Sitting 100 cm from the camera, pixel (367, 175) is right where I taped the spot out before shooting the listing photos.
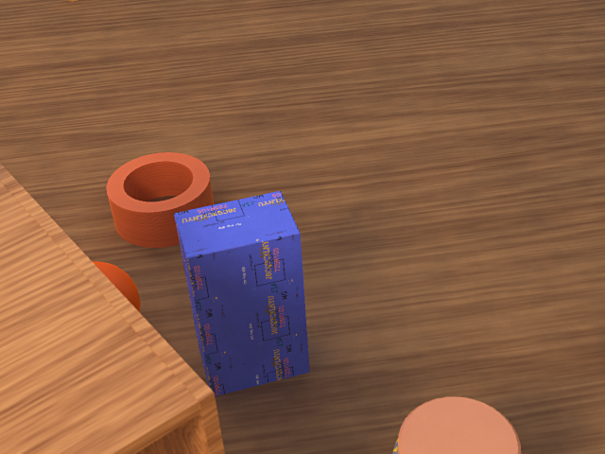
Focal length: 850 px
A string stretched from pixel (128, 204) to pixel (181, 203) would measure 5.6 cm.
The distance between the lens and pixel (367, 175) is 100 cm.
